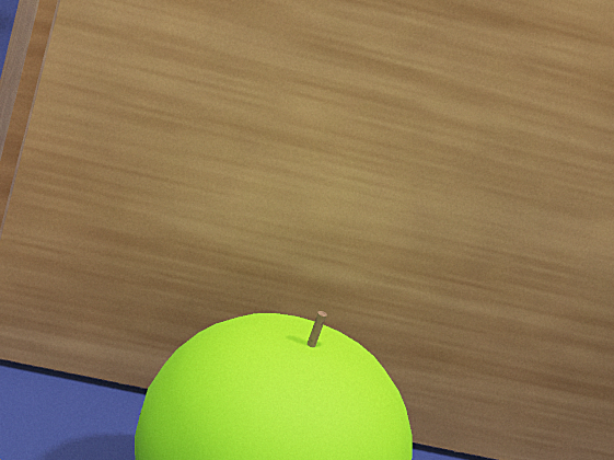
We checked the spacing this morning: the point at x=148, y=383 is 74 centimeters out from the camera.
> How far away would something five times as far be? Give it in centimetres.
370 centimeters.
